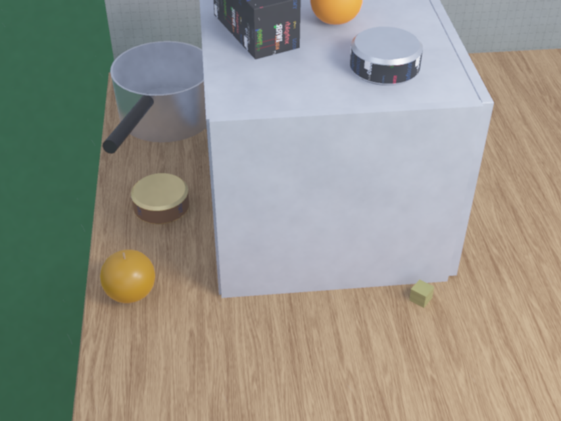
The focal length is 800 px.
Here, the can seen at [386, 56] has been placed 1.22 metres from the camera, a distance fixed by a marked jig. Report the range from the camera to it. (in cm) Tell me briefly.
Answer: According to the information above, 122 cm.
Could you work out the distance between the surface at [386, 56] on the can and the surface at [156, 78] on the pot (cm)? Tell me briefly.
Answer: I get 82.3 cm.
